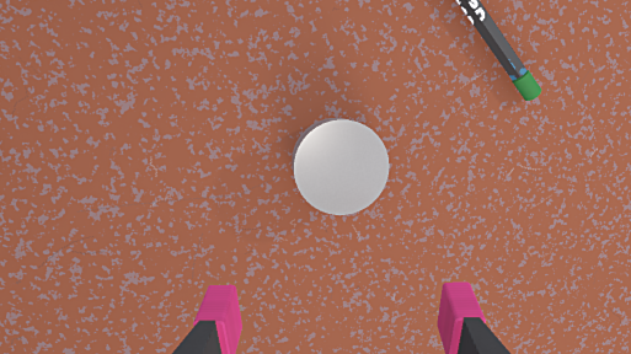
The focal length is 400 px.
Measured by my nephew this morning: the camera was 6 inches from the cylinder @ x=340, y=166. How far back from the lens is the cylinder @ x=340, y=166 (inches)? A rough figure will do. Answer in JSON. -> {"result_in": 6}
